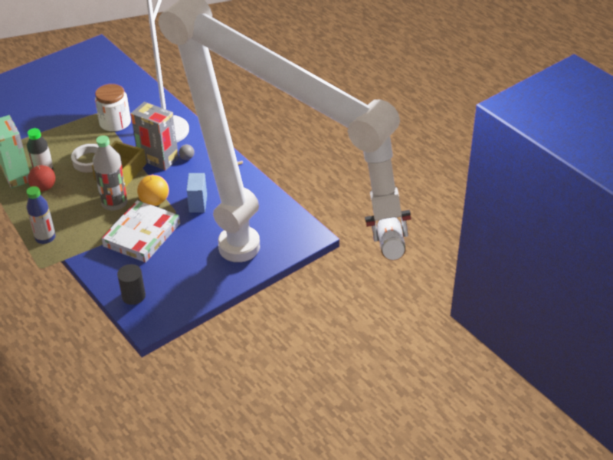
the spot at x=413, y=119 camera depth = 4.29 meters
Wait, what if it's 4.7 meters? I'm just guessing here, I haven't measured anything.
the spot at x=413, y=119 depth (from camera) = 4.29 meters
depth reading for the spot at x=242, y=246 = 2.48 meters
